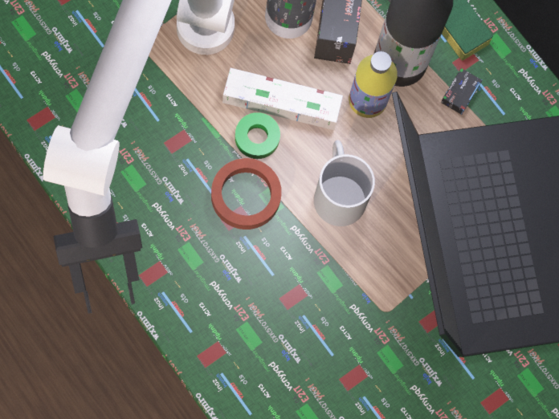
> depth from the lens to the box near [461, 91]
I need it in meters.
2.31 metres.
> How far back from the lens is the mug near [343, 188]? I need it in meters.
2.27 metres.
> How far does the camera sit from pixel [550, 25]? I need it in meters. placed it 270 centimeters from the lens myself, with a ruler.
2.7 metres.
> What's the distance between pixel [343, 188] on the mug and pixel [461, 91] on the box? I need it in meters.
0.24 metres.
